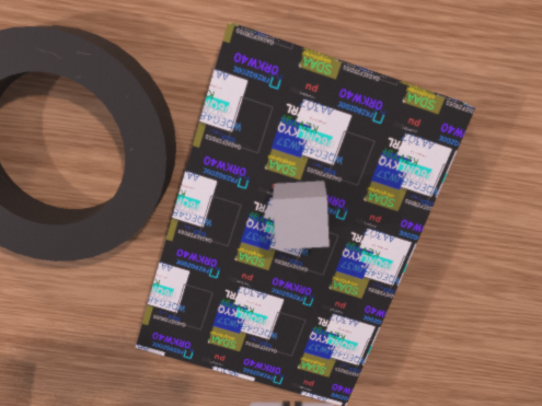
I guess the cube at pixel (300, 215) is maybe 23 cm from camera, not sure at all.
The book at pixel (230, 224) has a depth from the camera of 28 cm.
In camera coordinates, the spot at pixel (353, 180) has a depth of 27 cm.
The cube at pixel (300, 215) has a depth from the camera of 25 cm.
